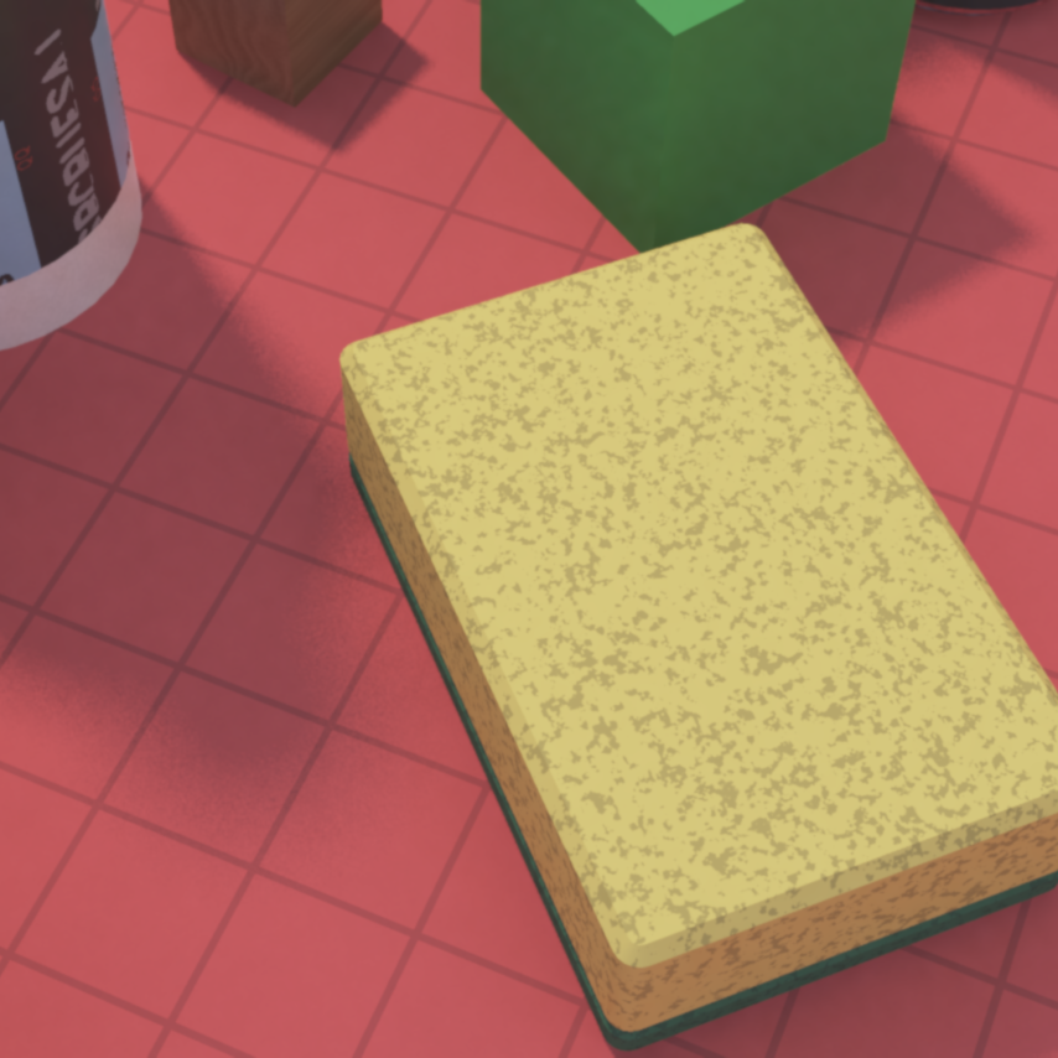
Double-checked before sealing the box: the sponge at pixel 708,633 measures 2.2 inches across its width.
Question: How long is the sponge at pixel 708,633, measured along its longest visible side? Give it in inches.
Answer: 3.3 inches.

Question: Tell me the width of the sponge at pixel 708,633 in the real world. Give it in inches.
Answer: From what you told me, 2.2 inches.

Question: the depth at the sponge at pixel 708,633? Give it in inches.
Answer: Depth: 8.6 inches.

